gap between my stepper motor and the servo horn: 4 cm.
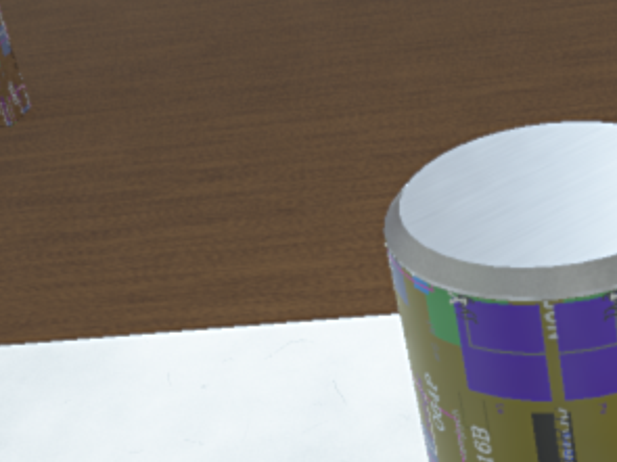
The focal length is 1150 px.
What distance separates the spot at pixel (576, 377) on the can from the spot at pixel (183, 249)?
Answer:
238 cm.
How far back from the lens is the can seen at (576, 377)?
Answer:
22 cm.
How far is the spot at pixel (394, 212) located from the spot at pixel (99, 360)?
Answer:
21 cm.
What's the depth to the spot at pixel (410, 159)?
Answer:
275 cm.
